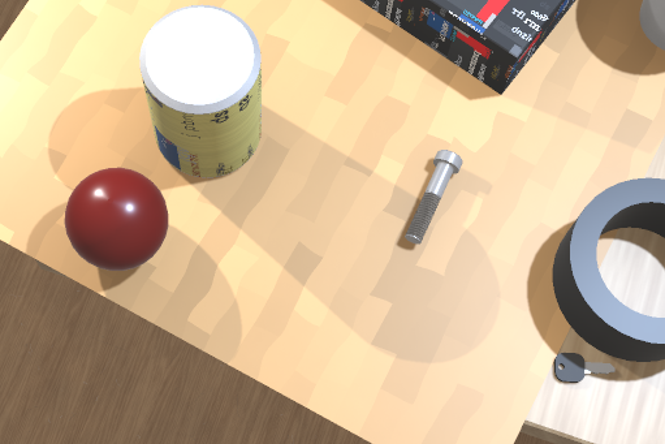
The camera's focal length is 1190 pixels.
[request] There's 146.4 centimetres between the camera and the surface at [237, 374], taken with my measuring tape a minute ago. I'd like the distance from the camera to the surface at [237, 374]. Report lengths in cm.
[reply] 146.4
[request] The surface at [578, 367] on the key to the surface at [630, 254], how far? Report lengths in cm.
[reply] 8.9
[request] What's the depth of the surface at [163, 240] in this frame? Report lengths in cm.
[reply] 75.9
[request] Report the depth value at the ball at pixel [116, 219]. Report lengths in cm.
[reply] 72.7
